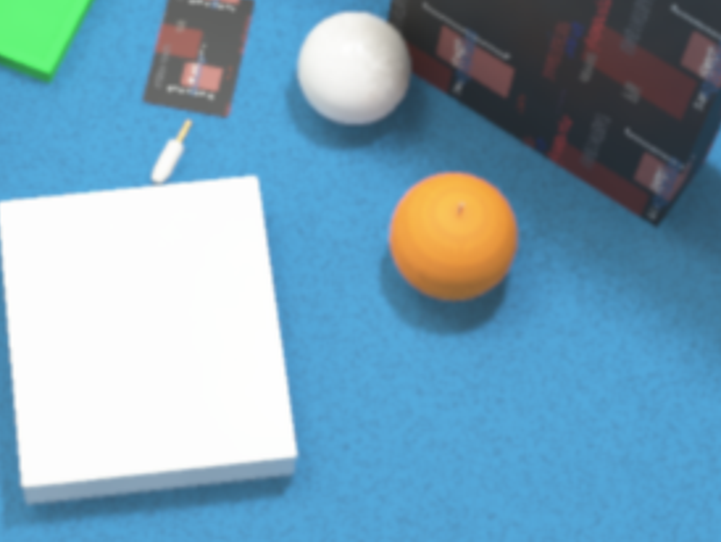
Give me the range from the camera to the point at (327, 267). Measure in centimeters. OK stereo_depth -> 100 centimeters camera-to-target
100
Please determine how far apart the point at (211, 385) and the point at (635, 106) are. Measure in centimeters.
21
